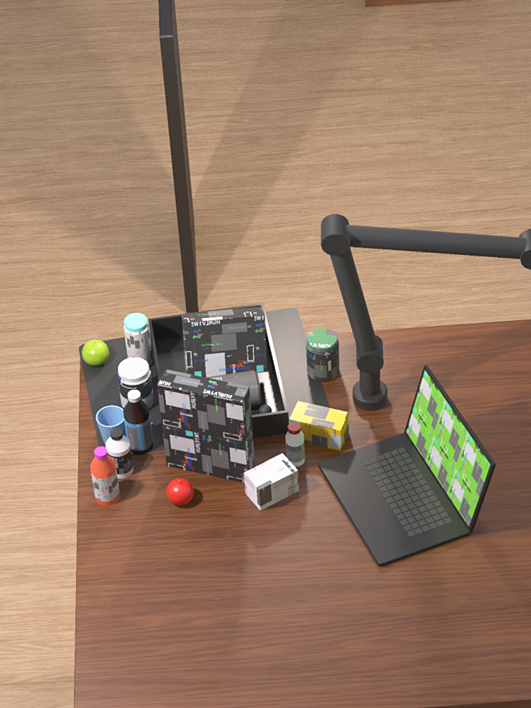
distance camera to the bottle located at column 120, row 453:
4.65m
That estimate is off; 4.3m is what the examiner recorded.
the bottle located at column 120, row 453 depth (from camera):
4.3m
